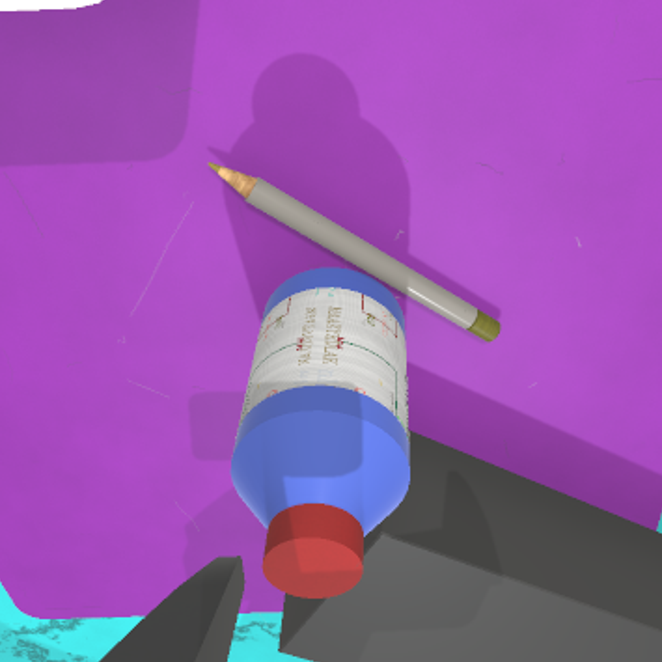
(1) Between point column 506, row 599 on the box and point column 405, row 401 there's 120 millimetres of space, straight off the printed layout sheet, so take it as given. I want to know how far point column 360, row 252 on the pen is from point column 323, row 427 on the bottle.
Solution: 85 millimetres
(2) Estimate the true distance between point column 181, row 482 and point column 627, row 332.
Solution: 234 millimetres
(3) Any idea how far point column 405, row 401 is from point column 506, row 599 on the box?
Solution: 120 millimetres
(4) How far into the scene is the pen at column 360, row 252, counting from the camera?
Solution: 296 millimetres
